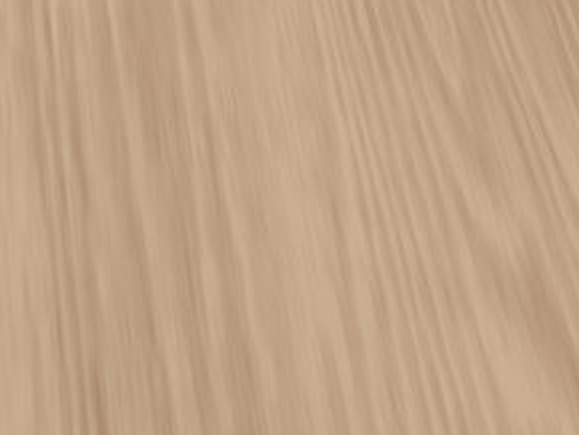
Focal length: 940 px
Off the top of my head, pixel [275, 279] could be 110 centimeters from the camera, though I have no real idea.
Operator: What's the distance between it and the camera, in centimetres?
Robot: 19.5
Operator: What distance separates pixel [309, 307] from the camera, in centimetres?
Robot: 19.4
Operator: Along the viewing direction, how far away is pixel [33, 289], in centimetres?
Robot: 18.5
